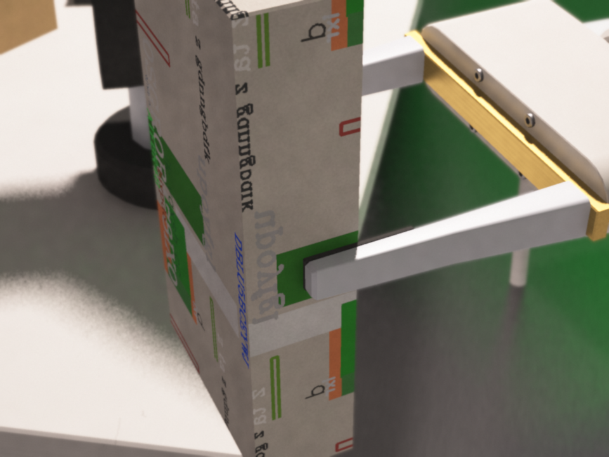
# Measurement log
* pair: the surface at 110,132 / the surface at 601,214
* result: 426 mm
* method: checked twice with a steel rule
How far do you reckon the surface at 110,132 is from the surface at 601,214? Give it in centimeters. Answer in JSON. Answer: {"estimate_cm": 42.6}
